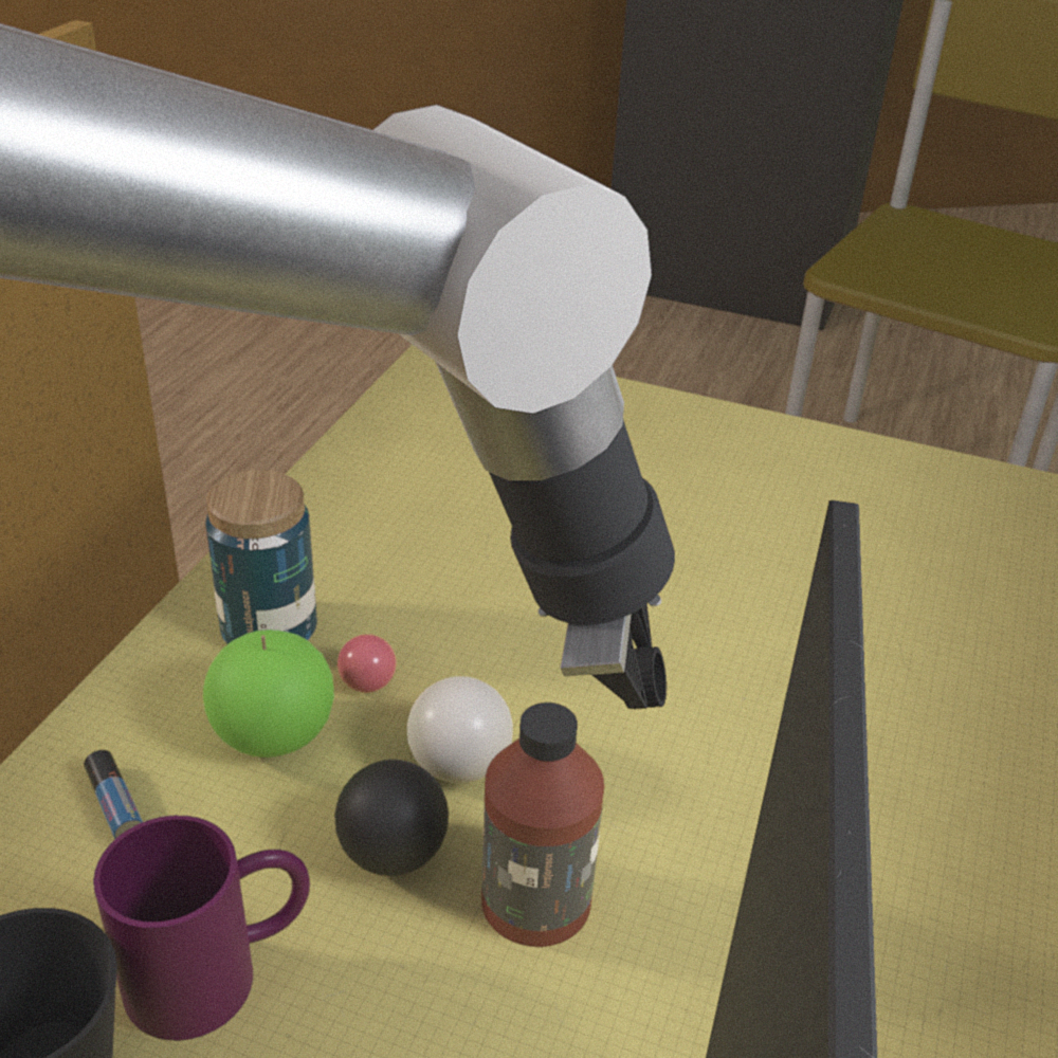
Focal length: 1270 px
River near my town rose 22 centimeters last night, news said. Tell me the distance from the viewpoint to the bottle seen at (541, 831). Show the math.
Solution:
Actual span ~ 6.2 cm
Opposite edges: (484, 822), (599, 827)
Span in the image = sqrt((599 - 484)**2 + (827 - 822)**2) = 115 px
Distance from the camera = focal length * actual span / span in the image = 1270 * 6.2 / 115 = 68.5 cm
